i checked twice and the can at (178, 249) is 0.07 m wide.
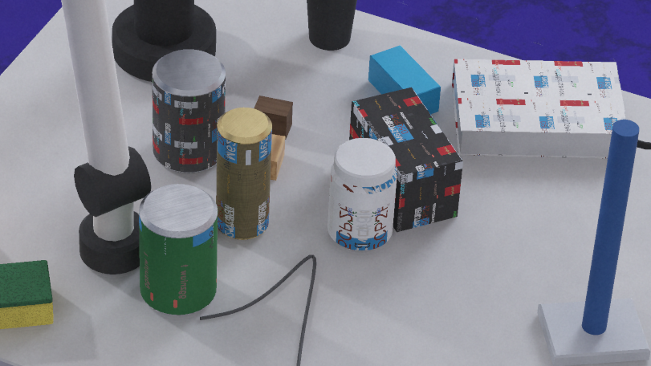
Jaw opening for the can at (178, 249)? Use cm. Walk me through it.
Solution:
True span = 7.0 cm (from the question)
No estimate is needed, so the answer is 7.0 cm.
